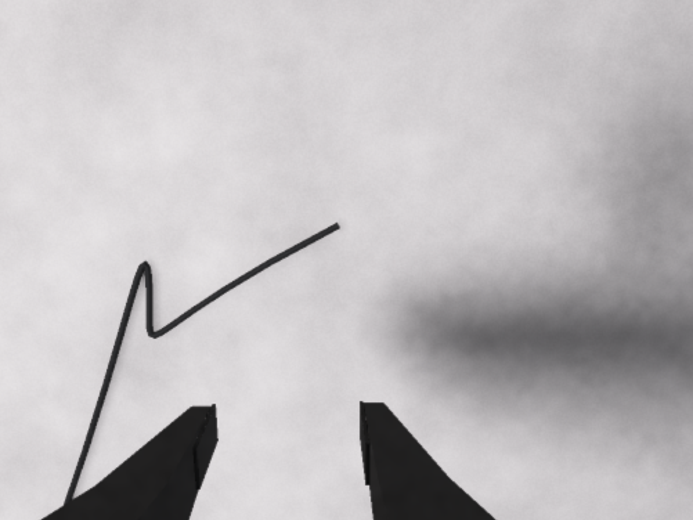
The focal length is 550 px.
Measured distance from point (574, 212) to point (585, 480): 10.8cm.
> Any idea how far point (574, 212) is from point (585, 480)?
10.8cm
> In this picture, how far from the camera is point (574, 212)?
about 20cm
